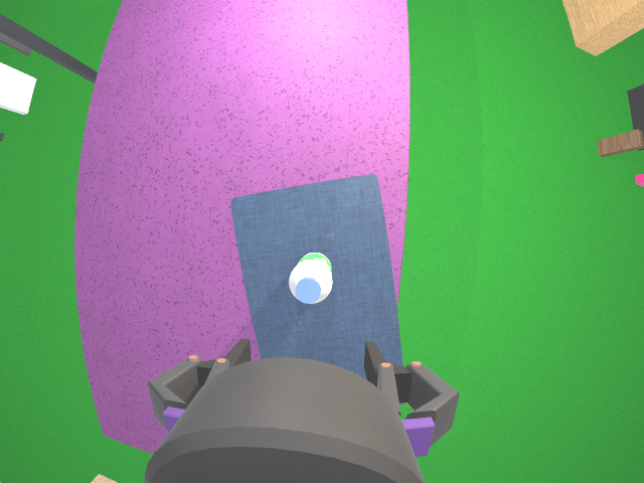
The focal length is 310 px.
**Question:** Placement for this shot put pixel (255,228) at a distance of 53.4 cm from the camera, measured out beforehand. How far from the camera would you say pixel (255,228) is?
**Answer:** That's 53.4 cm.

